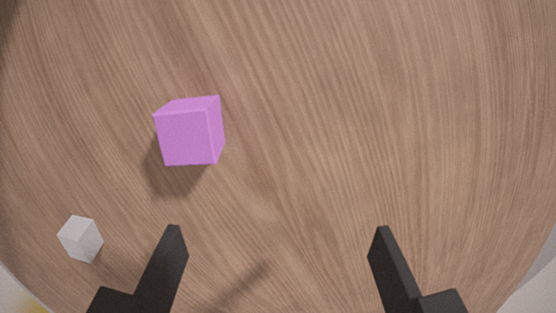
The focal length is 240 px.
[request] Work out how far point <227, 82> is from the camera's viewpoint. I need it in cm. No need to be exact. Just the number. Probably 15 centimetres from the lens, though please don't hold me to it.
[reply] 11
